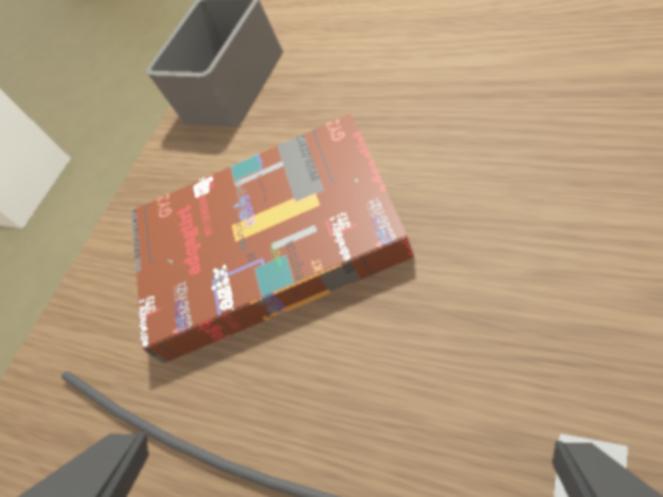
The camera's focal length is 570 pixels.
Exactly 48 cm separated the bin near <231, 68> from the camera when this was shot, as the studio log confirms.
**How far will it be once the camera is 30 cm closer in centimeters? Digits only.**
18

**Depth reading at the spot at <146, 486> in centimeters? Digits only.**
34.3

